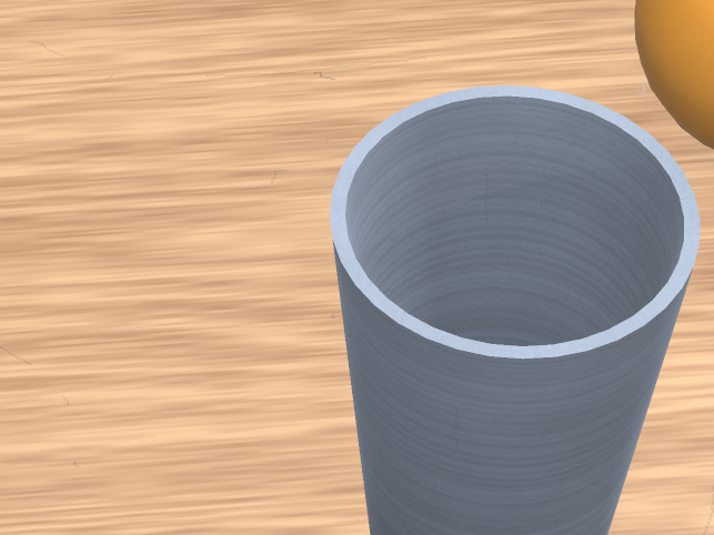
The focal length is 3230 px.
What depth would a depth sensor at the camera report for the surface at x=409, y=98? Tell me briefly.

78.1 cm or so.

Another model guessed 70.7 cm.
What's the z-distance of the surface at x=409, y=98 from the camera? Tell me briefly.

Looks like 78.1 cm.

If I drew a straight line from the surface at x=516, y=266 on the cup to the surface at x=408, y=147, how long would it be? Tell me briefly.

~4.5 cm

